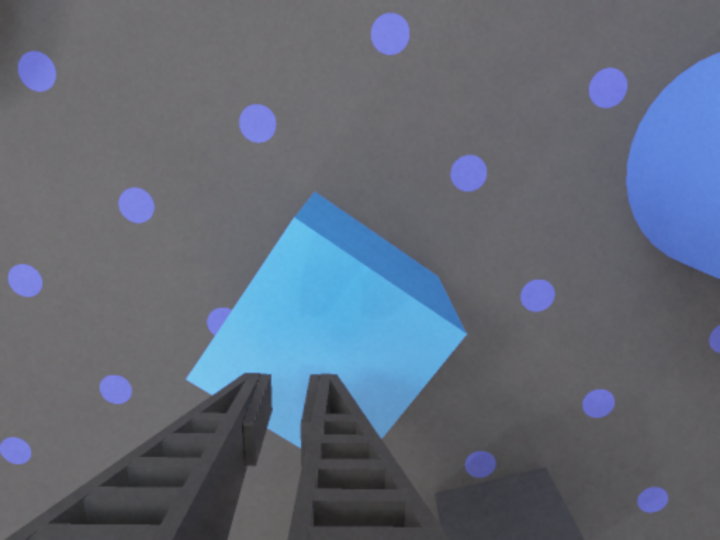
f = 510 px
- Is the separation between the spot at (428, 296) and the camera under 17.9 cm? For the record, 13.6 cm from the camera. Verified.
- Yes
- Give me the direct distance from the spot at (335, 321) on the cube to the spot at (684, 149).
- 10.2 cm
